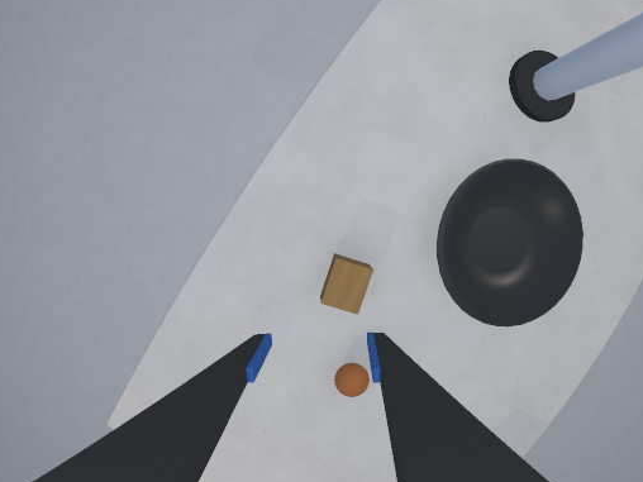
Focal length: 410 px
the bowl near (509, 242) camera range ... 17.8 inches
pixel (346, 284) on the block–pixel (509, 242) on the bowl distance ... 8 inches
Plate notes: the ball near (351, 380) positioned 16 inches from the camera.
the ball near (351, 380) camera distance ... 16 inches
